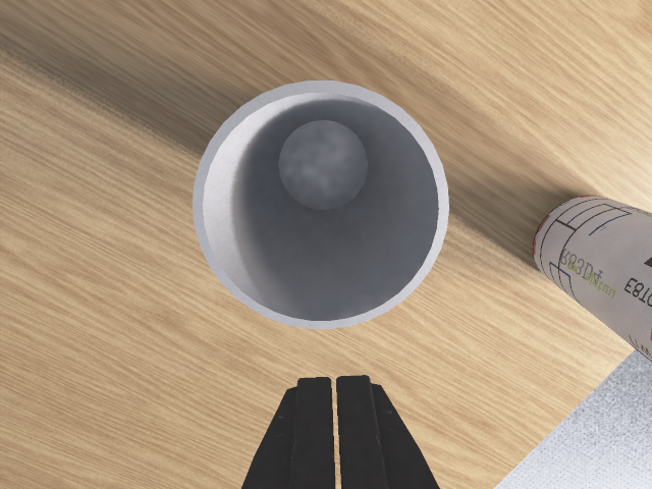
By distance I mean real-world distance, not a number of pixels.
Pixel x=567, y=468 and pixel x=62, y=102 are 1.6 m apart.
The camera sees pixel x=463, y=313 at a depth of 0.246 m.
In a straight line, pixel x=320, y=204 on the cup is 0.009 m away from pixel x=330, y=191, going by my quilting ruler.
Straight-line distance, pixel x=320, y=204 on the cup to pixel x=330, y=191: 0.009 m.
